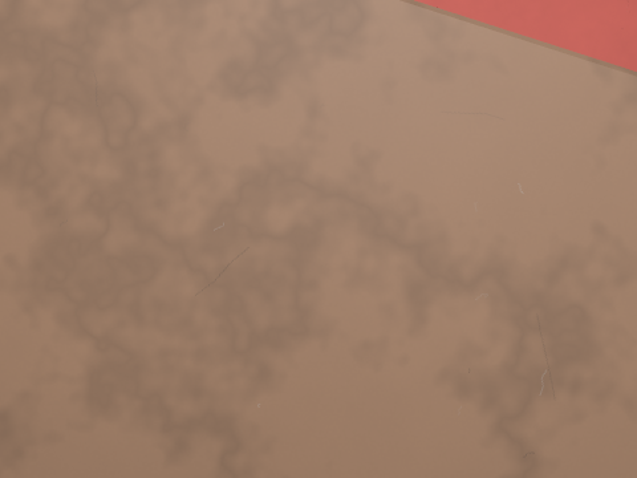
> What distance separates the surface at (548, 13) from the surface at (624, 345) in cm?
72.6
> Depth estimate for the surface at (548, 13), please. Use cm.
80.4
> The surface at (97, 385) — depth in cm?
17.9
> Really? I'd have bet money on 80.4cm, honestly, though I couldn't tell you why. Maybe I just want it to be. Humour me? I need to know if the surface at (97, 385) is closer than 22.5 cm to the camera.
yes
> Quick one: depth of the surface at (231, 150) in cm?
17.8
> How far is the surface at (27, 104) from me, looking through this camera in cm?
17.7
